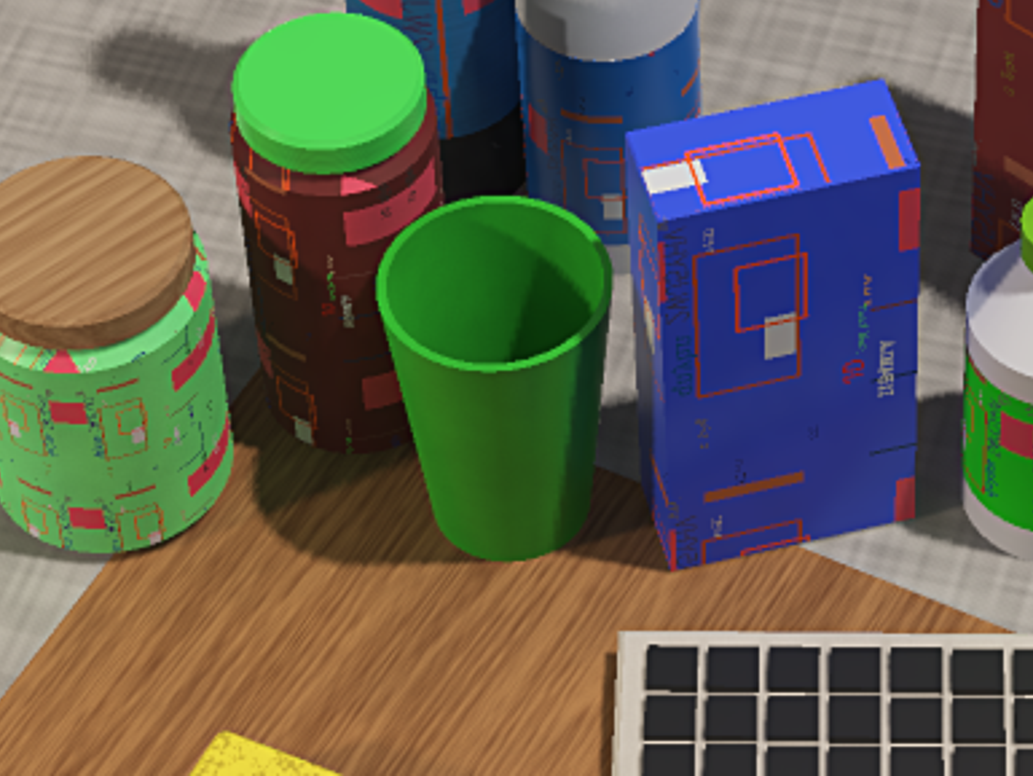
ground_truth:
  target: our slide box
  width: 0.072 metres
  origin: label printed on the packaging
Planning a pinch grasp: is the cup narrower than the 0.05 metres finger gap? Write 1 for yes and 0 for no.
0
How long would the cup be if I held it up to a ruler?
0.12 metres
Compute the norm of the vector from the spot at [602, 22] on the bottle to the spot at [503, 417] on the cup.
0.14 metres
